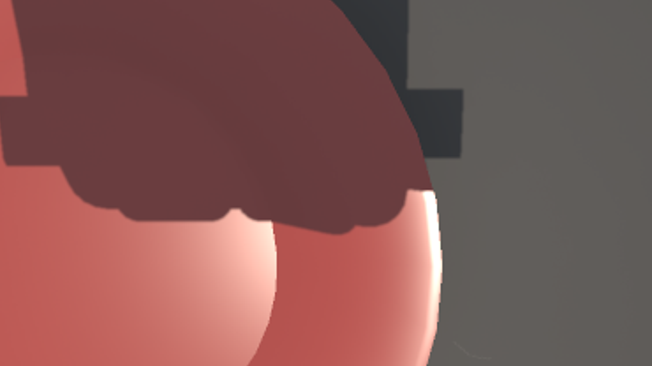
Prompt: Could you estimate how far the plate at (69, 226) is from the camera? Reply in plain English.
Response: The camera depth at the plate at (69, 226) is 212 millimeters.

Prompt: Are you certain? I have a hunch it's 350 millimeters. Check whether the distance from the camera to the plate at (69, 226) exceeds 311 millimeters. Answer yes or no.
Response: no

